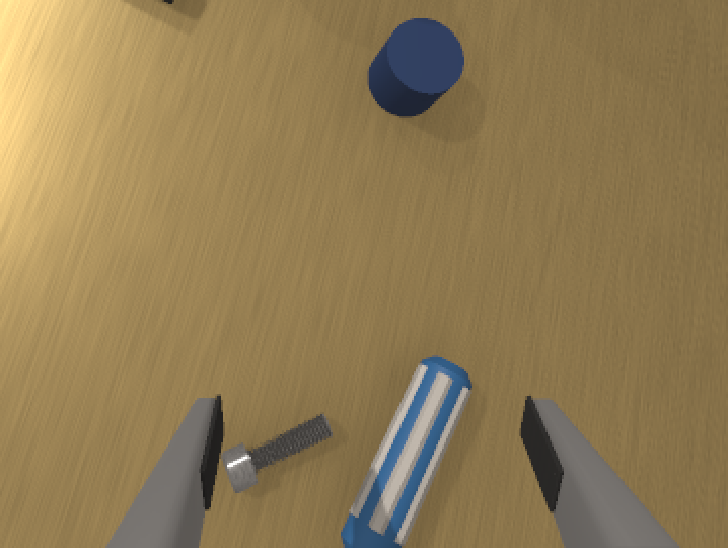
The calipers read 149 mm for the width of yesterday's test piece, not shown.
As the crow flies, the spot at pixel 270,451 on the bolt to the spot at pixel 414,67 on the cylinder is 130 mm.
